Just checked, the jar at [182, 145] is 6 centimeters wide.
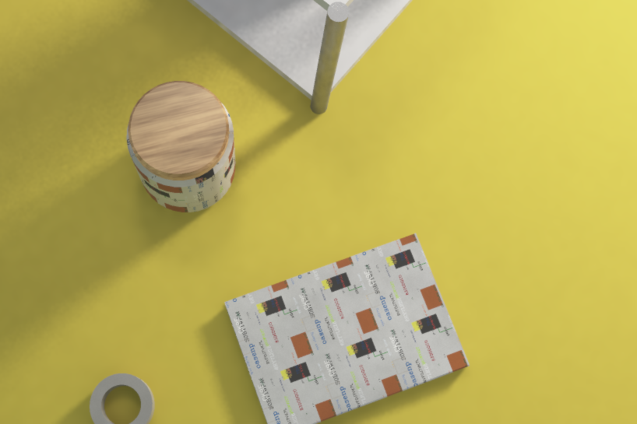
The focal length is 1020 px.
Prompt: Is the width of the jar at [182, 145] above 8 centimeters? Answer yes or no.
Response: no

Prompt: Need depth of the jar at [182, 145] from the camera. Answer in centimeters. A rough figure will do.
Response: 57

